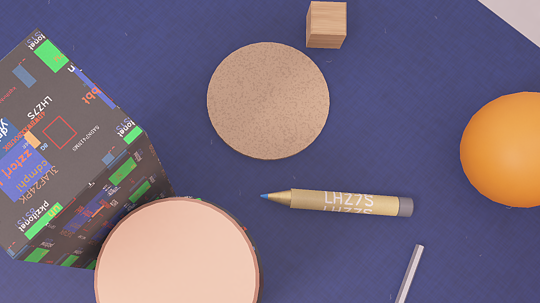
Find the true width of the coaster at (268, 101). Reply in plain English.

That'd be about 94 mm.

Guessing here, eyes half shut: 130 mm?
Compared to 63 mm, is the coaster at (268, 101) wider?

yep

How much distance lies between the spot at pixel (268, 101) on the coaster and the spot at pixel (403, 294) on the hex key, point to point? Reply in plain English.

Around 174 mm.

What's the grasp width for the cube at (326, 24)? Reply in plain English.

Probably around 30 mm.

